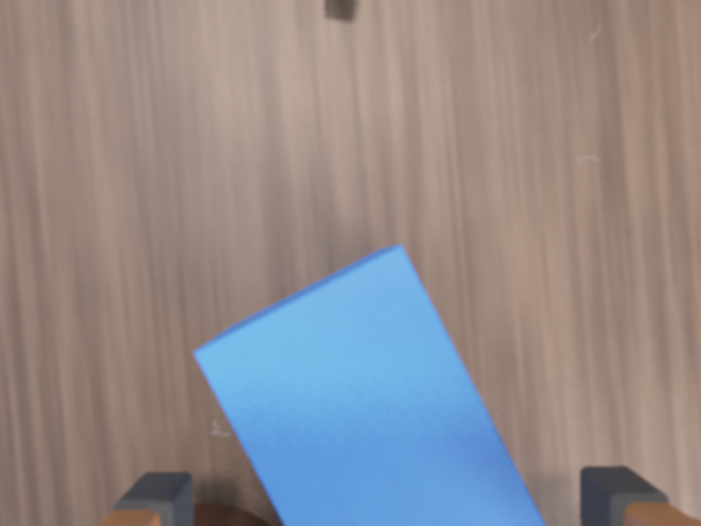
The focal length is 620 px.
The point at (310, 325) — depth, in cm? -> about 12 centimetres
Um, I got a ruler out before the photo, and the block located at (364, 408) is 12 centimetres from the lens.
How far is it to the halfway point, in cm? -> 6 centimetres
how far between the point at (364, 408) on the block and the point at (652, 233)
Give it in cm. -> about 10 centimetres
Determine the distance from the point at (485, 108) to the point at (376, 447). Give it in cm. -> about 9 centimetres
